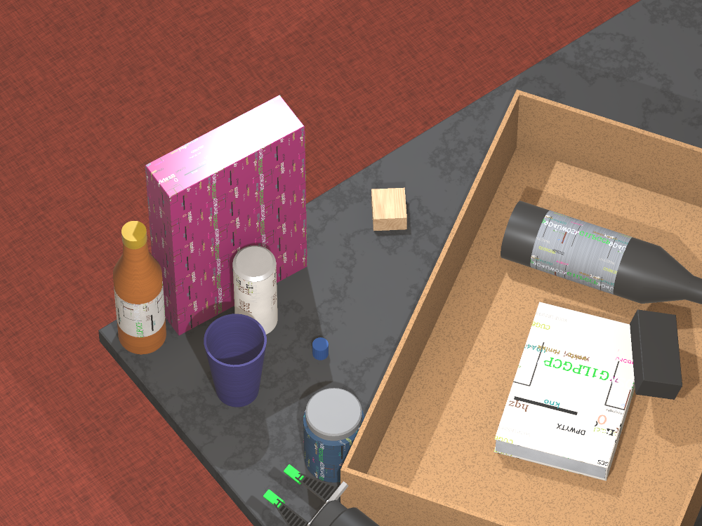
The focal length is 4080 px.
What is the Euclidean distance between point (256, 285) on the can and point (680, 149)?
1.9 ft
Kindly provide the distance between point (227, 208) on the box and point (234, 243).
0.3 ft
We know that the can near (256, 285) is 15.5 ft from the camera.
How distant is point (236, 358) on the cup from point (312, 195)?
4.1 ft
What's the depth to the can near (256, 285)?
15.5 ft
